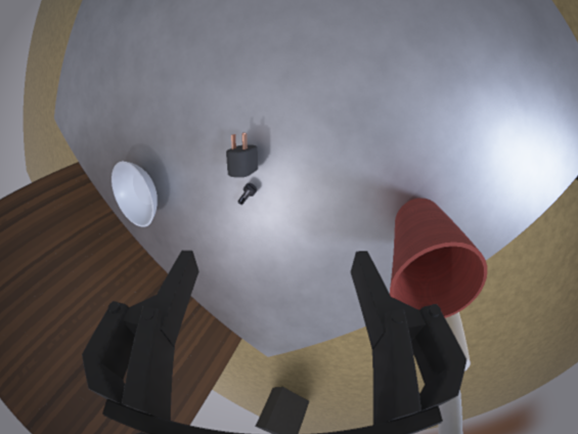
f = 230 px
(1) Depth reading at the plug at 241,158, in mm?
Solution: 213
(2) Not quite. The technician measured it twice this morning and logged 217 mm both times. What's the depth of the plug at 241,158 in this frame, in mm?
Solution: 217
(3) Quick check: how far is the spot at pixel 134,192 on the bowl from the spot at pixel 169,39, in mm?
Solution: 256
